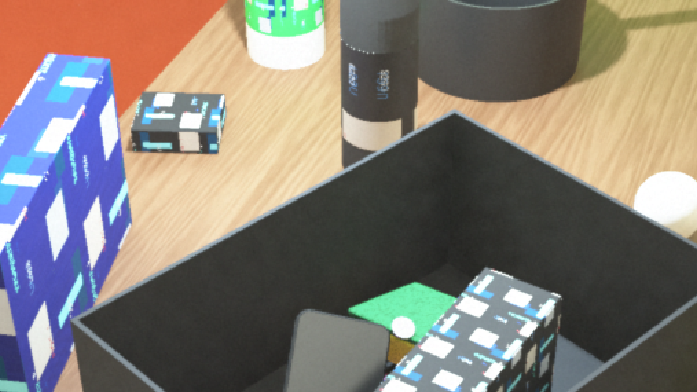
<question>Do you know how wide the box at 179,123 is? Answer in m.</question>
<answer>about 0.09 meters</answer>
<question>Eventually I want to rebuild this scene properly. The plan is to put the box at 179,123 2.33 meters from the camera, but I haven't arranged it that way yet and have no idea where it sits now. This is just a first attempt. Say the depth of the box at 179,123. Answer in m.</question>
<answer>about 1.49 meters</answer>
